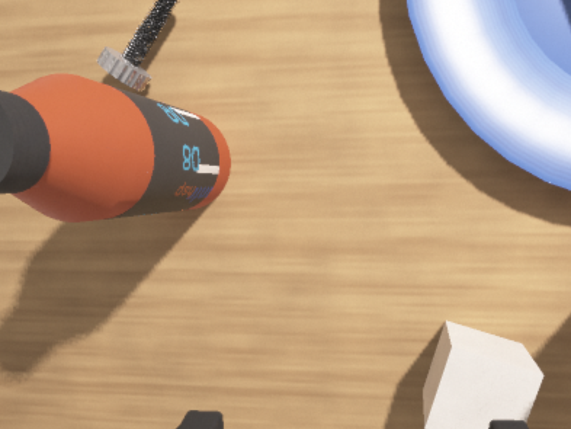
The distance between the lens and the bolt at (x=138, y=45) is 250 millimetres.
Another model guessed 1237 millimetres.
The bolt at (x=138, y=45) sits 250 millimetres from the camera.
